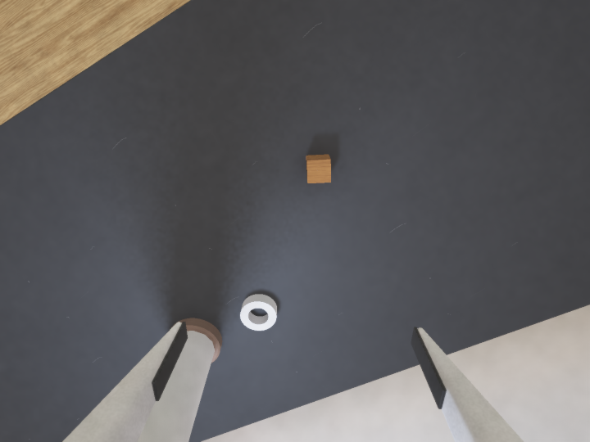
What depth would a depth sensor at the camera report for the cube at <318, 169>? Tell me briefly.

Approximately 402 millimeters.

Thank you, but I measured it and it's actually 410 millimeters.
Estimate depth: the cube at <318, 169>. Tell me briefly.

410 millimeters, going by the figure you gave.

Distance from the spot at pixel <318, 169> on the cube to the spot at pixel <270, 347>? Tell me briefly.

Straight line: 334 millimeters.

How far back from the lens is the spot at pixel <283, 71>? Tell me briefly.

393 millimeters.

